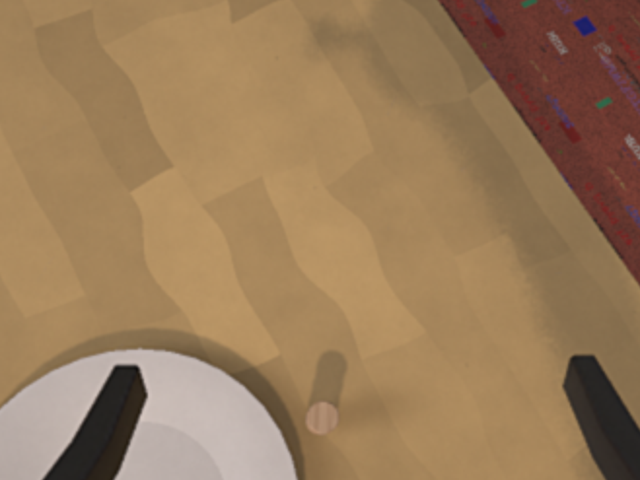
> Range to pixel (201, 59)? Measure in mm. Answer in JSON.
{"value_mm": 554}
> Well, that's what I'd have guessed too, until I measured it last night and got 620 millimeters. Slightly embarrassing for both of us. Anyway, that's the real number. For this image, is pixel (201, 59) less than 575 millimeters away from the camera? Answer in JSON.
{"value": false}
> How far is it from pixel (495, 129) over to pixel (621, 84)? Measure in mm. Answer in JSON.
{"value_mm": 1367}
